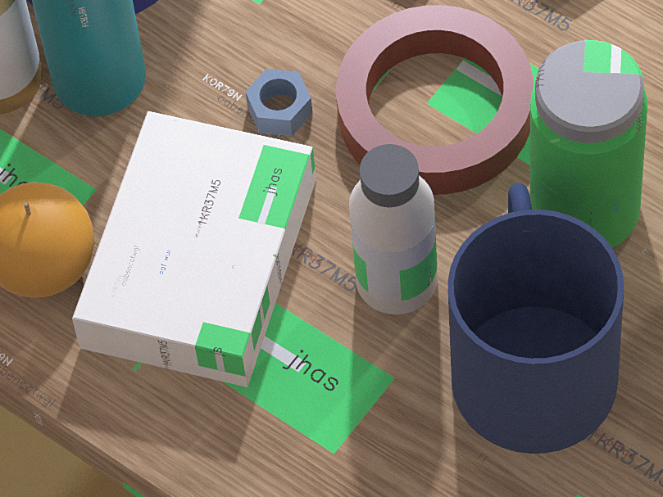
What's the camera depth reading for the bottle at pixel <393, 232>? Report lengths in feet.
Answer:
5 ft
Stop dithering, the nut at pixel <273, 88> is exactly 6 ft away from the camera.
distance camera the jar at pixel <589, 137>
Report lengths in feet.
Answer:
5 ft
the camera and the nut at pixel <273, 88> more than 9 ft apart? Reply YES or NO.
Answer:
NO
